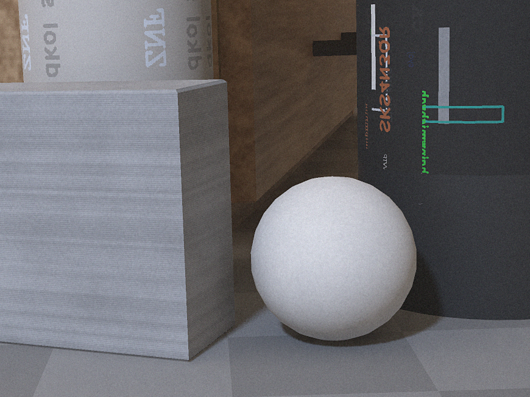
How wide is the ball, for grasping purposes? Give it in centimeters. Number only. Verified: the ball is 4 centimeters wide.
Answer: 4
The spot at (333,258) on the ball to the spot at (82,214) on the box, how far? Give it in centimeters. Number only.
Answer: 6.2
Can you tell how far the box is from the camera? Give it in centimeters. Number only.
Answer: 27.2
